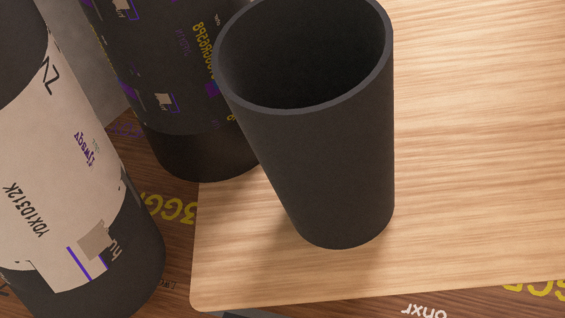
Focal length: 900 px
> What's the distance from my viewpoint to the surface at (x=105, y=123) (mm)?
520 millimetres
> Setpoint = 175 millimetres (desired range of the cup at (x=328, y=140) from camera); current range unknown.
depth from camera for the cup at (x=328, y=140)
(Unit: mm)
359 millimetres
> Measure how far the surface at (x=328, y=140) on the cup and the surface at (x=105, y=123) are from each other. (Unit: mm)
202 millimetres
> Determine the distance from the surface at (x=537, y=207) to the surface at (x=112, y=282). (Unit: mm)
203 millimetres
